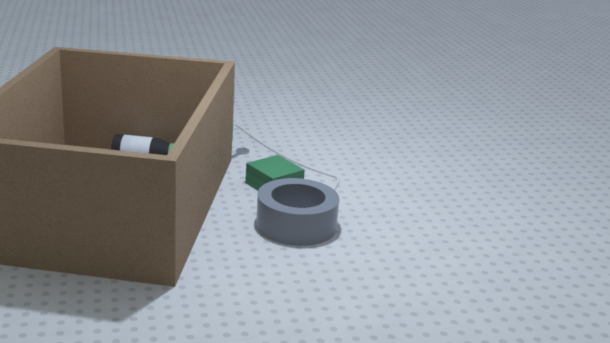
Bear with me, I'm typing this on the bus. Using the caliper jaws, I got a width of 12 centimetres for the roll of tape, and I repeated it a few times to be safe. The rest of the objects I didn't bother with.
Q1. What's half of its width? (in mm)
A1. 60 mm

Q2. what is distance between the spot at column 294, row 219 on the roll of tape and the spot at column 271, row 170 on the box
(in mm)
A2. Around 182 mm

